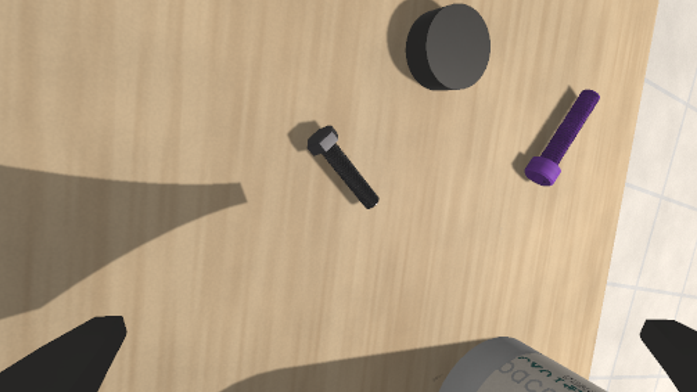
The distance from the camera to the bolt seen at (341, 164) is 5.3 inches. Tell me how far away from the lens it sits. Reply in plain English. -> The z-distance from the camera to the bolt seen at (341, 164) is 5.3 inches.
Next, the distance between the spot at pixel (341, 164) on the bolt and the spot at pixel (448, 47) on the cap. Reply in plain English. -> As the crow flies, the spot at pixel (341, 164) on the bolt to the spot at pixel (448, 47) on the cap is 2.1 inches.
